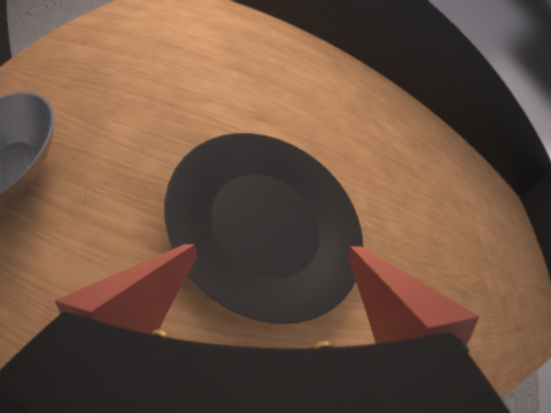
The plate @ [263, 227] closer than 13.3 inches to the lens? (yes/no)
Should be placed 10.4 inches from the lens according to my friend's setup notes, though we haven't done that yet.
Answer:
yes
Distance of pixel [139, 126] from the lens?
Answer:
around 9.1 inches
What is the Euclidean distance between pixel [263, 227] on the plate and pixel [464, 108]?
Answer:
around 38 inches
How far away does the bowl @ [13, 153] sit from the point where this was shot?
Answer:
around 5.9 inches
